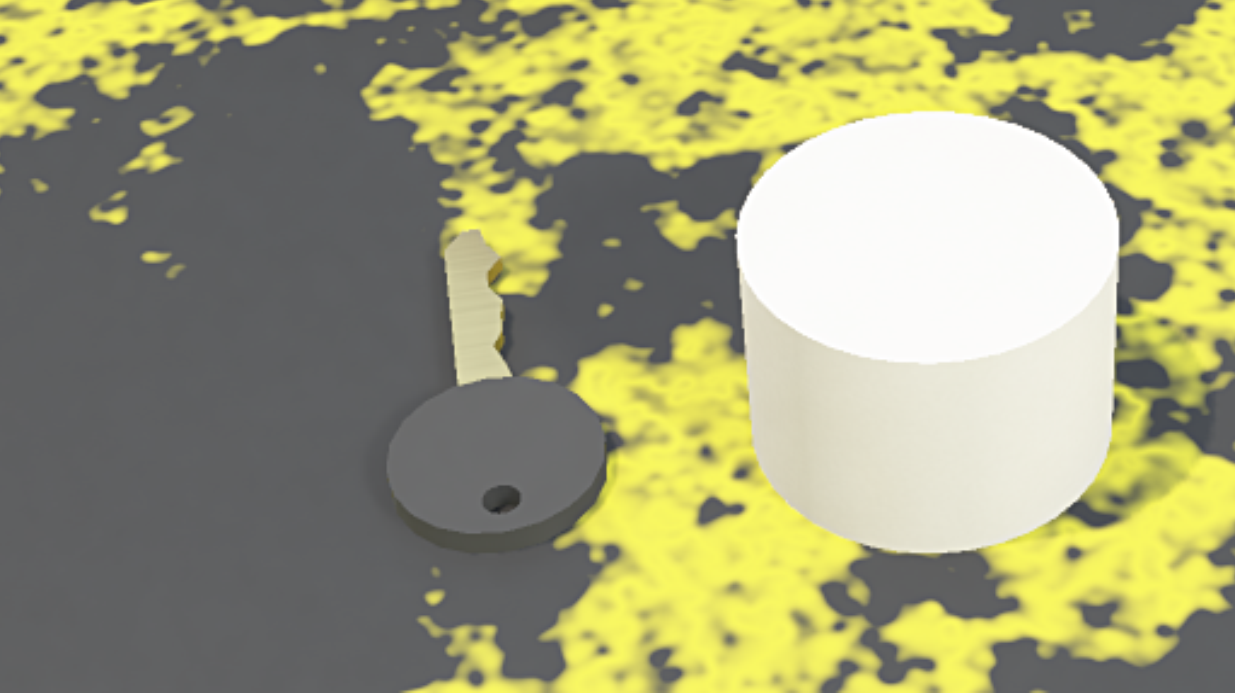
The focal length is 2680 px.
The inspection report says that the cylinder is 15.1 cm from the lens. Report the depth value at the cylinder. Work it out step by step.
Distance from the camera ≈ 15.1 cm, as given
No estimate is needed, so the answer is 15.1 cm.
